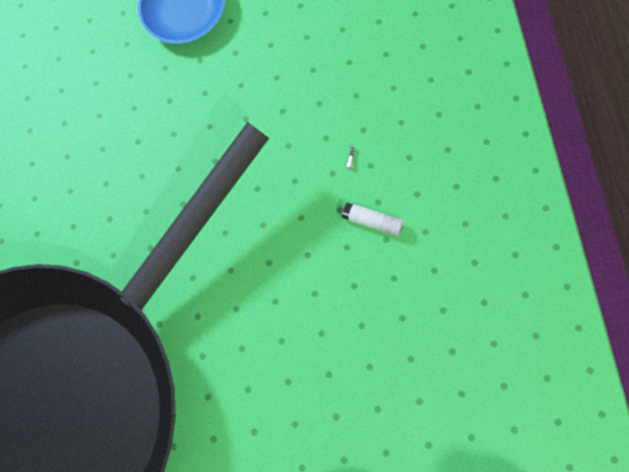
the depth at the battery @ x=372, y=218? about 21.8in
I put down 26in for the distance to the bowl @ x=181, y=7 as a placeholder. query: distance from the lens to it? about 25.1in
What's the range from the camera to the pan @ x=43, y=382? about 22.2in
